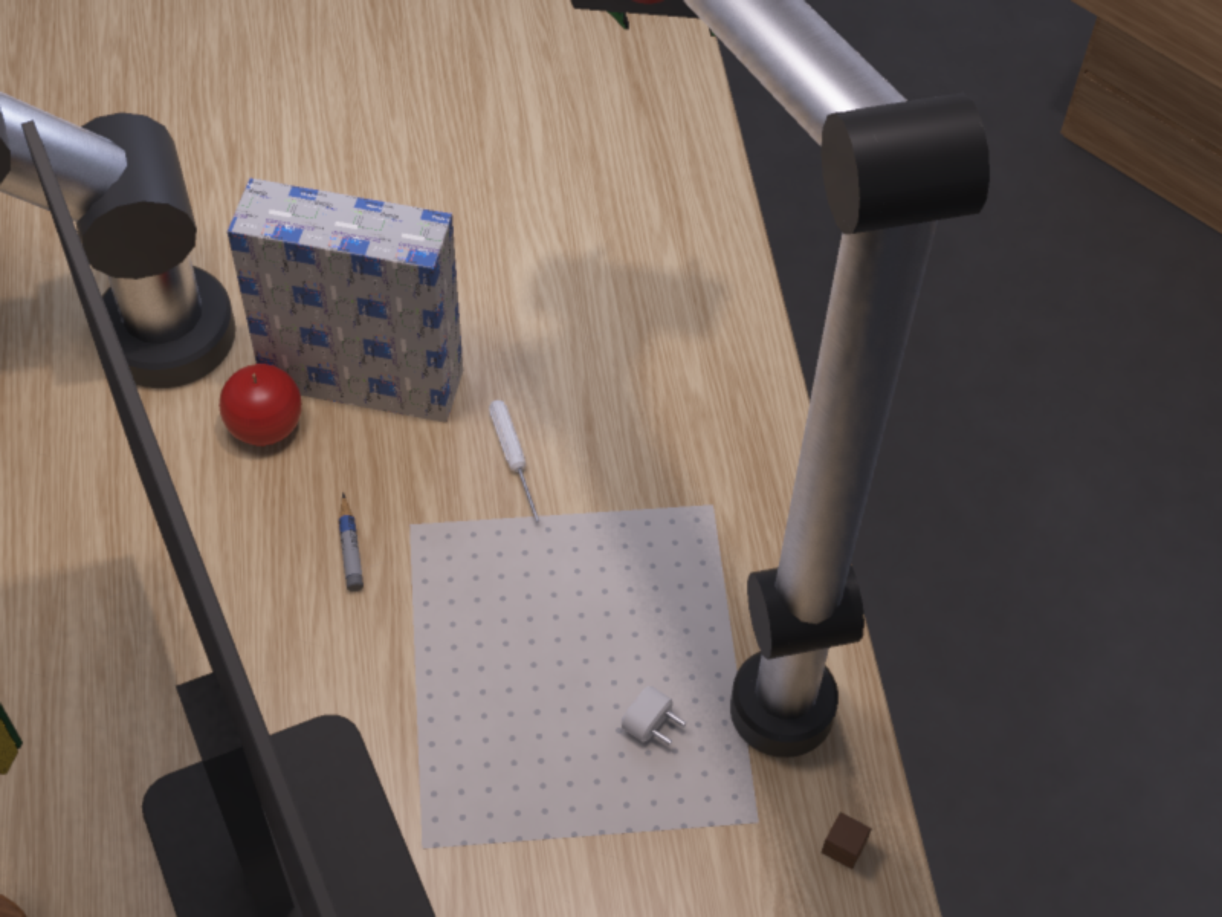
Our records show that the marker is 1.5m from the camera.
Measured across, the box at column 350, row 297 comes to 0.18m.
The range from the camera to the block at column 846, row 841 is 1.36m.
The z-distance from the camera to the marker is 1.5m.
